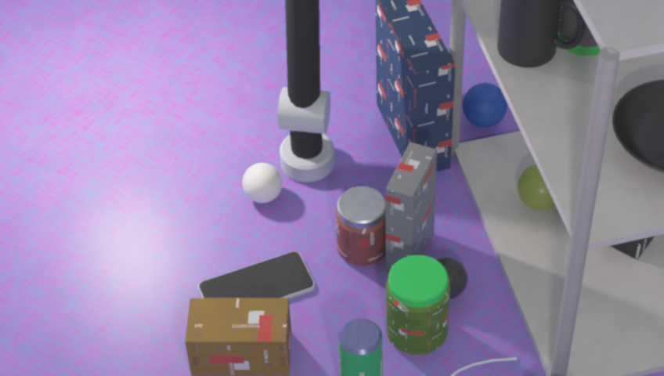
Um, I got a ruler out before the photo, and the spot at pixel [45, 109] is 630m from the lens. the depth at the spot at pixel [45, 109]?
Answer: 630m can't be right. It looks like about 2.14m.
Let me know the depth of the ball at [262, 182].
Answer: Approximately 1.96m
